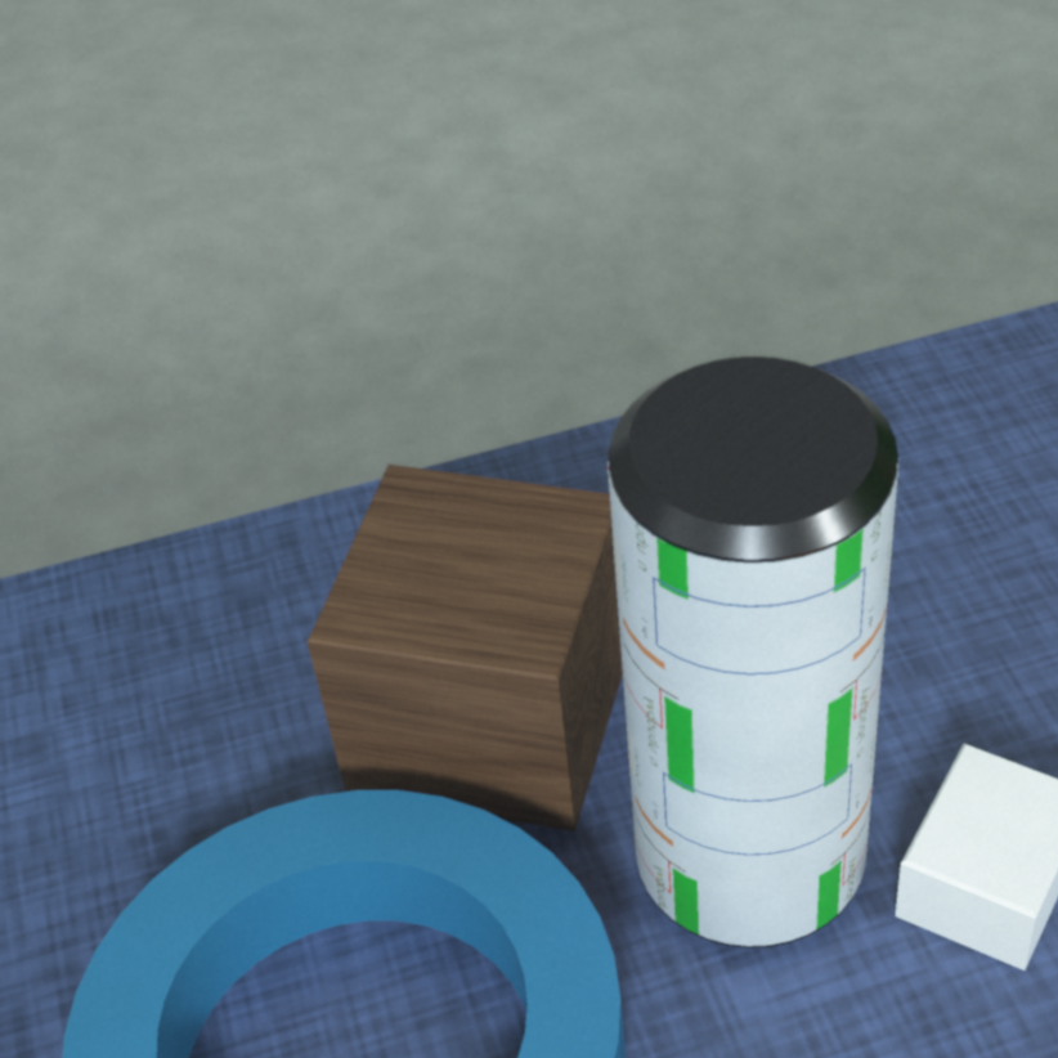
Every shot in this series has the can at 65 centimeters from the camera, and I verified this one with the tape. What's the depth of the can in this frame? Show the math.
Depth = 65.0 cm (your figure)
Answer: 65.0 cm
